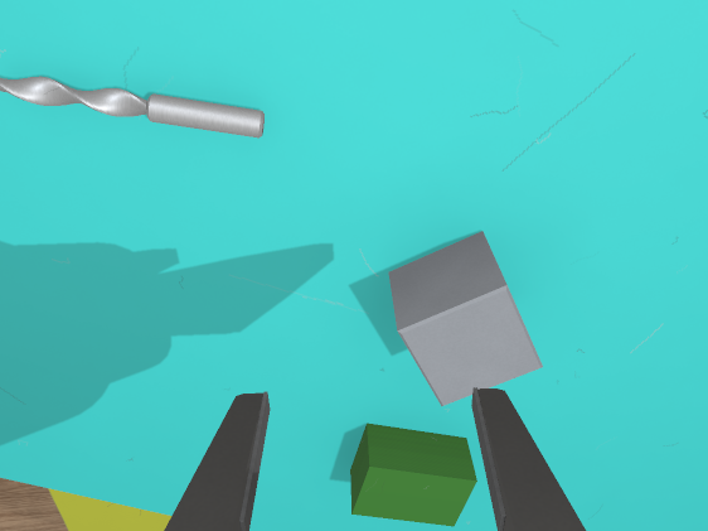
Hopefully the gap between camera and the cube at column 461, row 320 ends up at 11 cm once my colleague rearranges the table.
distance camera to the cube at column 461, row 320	19 cm
